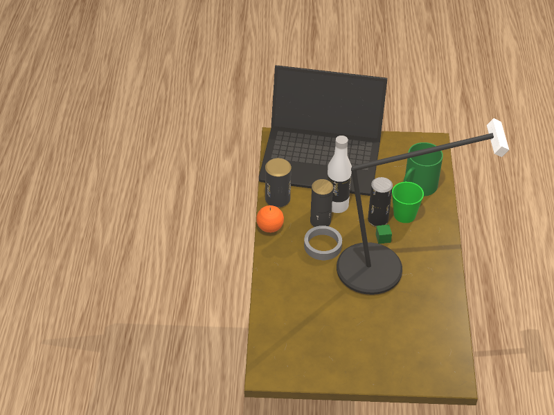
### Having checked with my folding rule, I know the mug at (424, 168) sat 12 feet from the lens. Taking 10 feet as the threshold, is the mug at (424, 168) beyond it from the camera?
yes

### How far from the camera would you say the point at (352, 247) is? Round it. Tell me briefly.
The depth is 12 feet.

